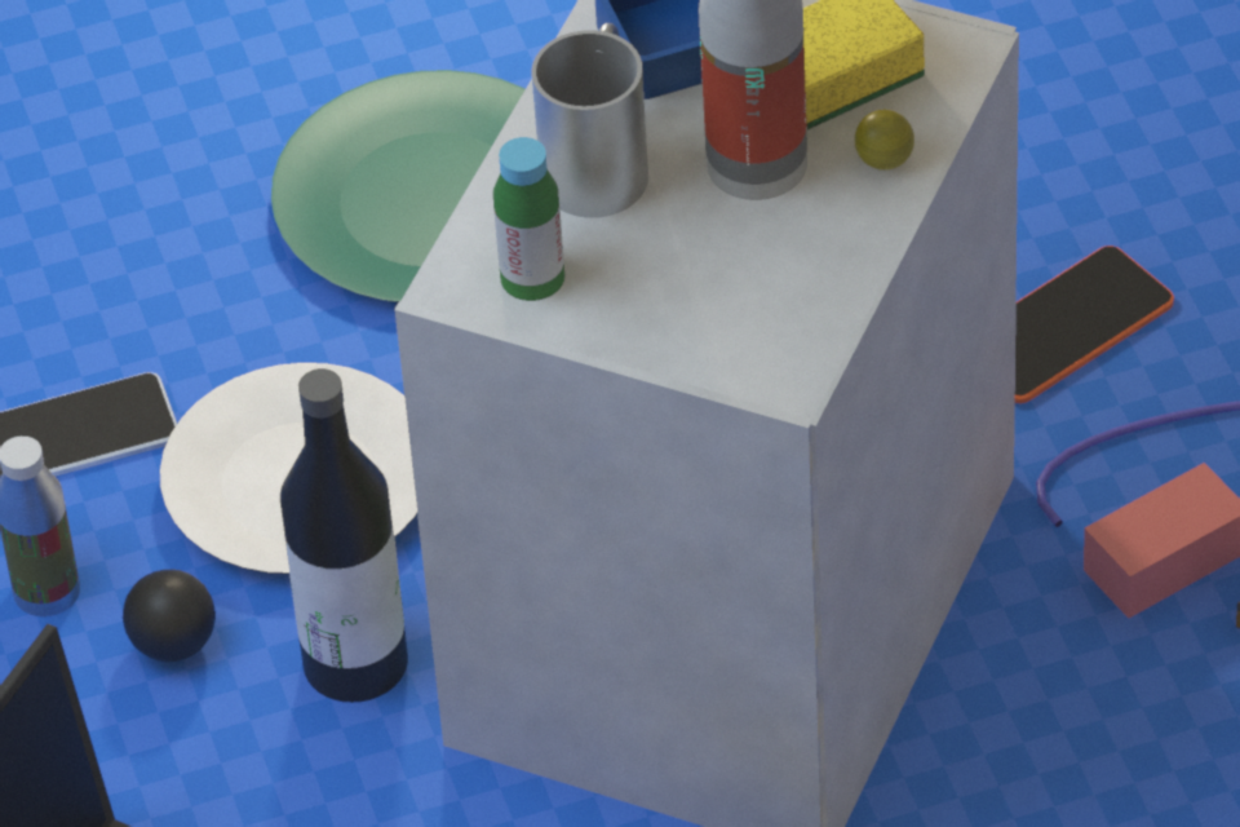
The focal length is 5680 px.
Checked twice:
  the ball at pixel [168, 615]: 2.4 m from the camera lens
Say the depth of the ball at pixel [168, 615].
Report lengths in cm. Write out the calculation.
Distance from the camera ~ 240.0 cm (from the question)
No estimate is needed, so the answer is 240.0 cm.
